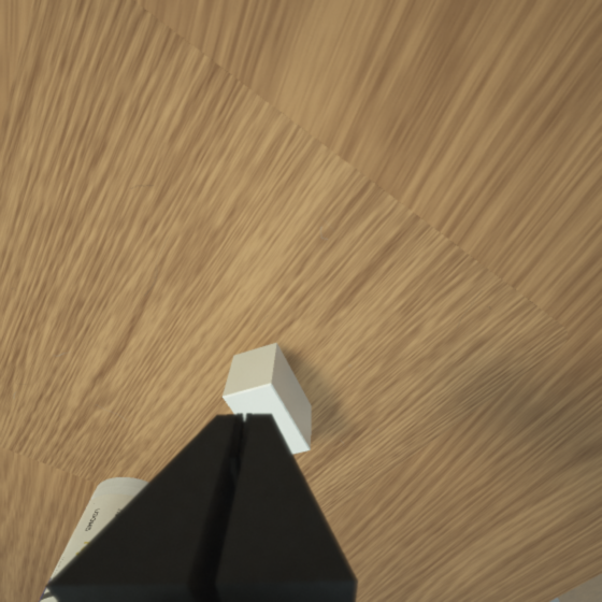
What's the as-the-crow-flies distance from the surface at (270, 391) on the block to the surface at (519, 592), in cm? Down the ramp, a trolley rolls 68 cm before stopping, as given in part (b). 41.4
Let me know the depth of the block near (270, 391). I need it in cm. 22.1
